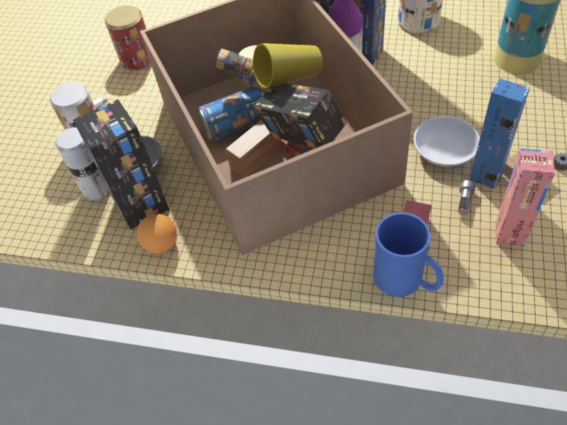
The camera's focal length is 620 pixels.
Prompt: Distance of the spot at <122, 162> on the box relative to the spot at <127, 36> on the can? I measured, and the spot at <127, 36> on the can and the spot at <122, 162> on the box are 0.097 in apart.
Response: 0.097 in can't be right. It looks like about 15.5 in.

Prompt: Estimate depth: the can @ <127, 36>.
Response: Somewhere near 47.3 in.

